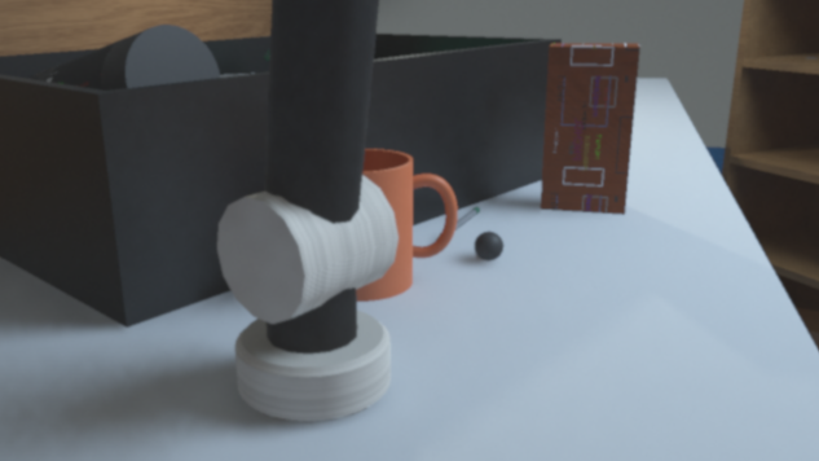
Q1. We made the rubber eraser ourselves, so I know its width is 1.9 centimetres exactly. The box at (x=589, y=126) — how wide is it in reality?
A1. ~8.7 centimetres

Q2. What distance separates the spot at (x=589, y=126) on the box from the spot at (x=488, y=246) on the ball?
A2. ~21.4 centimetres

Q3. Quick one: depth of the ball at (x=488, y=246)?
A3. ~65.9 centimetres

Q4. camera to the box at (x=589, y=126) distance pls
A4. ~78.3 centimetres

